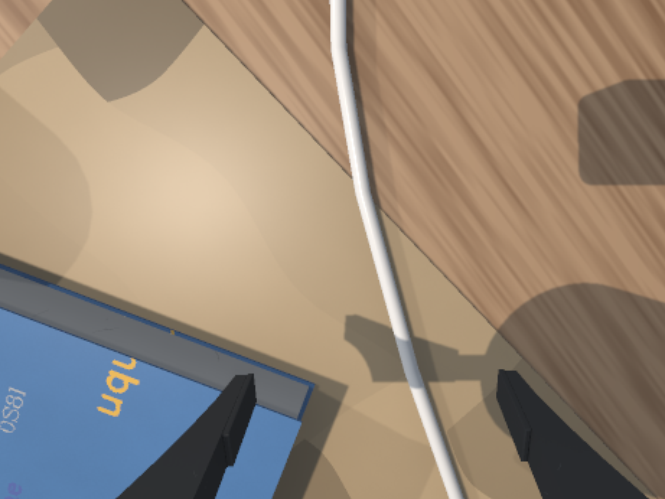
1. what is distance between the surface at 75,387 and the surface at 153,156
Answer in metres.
0.087 metres
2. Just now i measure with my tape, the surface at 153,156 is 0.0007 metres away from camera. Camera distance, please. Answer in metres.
Roughly 0.184 metres. The 0.0007 metres figure must have the wrong number or unit.
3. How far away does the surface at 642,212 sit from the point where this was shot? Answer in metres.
0.164 metres
